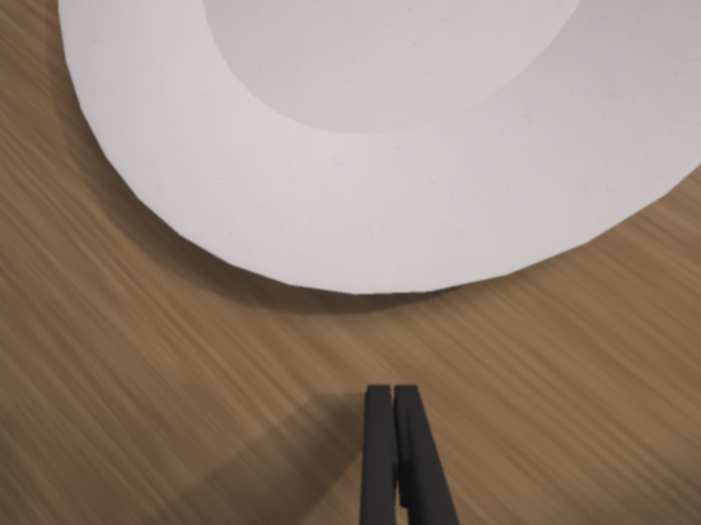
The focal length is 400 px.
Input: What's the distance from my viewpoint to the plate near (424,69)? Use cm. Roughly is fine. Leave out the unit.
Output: 13
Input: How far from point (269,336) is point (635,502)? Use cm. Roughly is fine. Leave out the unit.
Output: 12
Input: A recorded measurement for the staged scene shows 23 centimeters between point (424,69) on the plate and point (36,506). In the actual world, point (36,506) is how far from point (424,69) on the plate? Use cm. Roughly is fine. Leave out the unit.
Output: 23
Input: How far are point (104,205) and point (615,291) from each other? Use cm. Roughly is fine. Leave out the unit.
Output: 19
